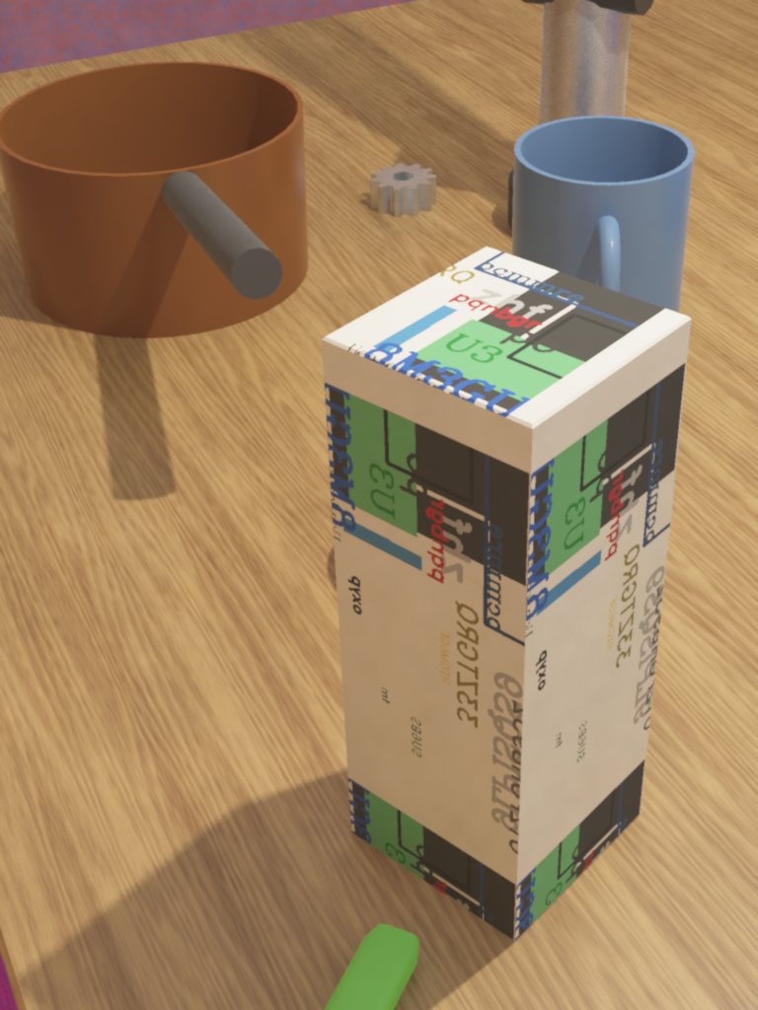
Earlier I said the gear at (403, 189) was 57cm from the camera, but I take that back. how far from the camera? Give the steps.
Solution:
True size ≈ 4.1 cm
Opposite edges: (370, 190), (435, 190)
Size in the image = 435 - 370 = 65 px
Focal length ≈ 1490 px
Depth = focal length × true size / size in the image = 1490 × 4.1 / 65 = 94.0 cm
